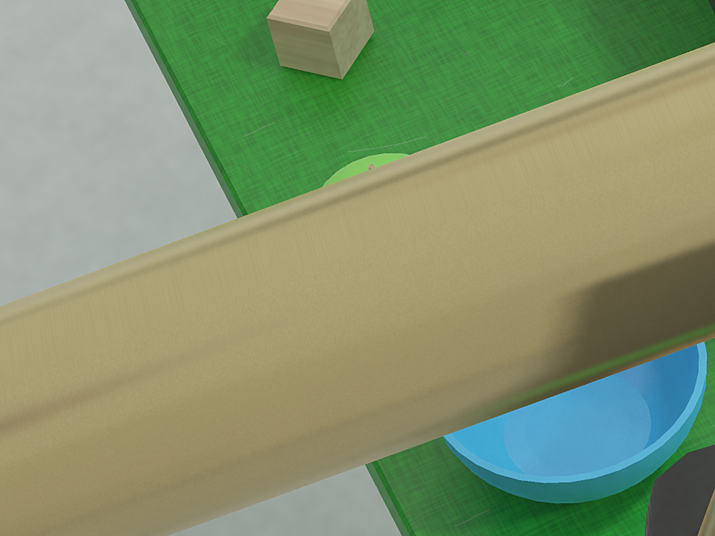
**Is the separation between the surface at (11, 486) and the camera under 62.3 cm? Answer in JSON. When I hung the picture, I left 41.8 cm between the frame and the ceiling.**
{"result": true}

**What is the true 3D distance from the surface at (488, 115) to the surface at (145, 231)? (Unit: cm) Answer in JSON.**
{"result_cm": 134.8}

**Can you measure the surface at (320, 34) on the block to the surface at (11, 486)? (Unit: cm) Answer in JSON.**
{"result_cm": 65.4}

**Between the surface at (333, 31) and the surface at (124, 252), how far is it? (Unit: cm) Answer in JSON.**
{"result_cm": 131.6}

